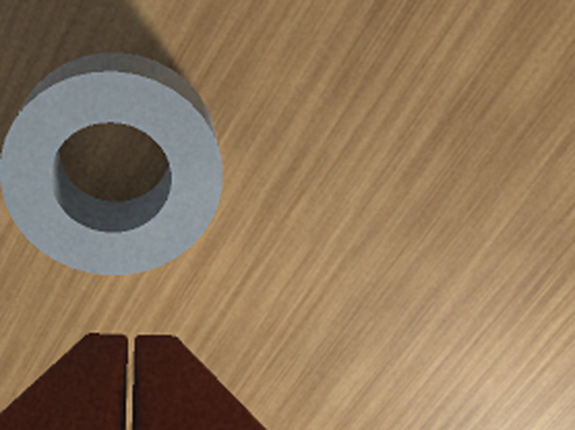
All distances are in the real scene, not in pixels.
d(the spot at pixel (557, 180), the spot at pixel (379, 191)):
2 inches
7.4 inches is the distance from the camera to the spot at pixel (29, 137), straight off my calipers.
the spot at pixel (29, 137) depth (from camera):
7.4 inches
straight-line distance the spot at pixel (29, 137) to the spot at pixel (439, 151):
4.9 inches
